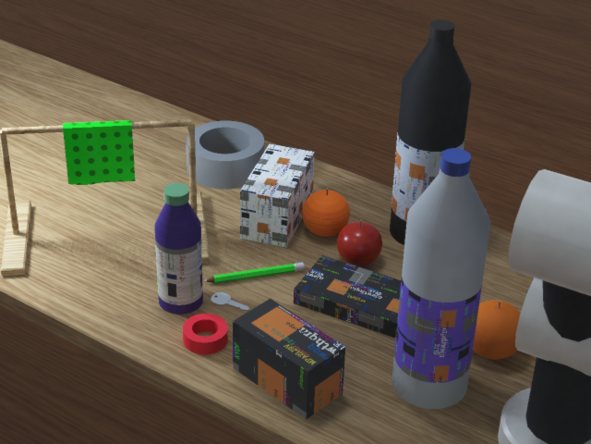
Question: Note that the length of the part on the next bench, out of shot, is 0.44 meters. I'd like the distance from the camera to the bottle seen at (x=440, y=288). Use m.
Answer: 1.24

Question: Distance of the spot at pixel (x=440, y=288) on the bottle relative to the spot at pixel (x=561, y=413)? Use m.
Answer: 0.18

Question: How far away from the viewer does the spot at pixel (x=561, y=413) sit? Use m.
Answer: 1.22

